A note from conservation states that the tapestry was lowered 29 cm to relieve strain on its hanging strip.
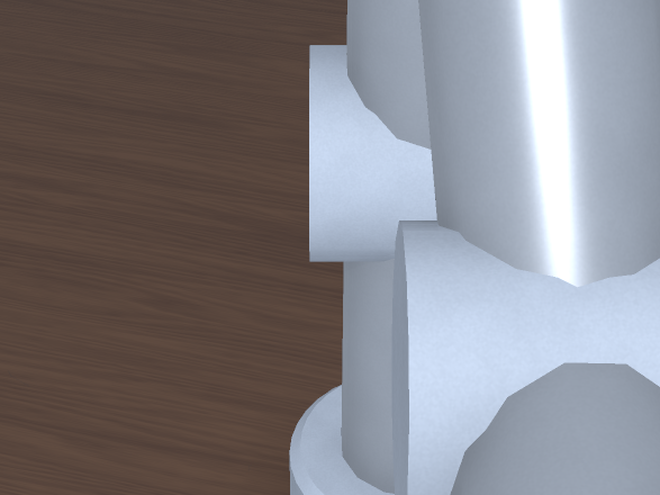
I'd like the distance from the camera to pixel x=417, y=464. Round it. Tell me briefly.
Roughly 28 cm from the viewpoint.
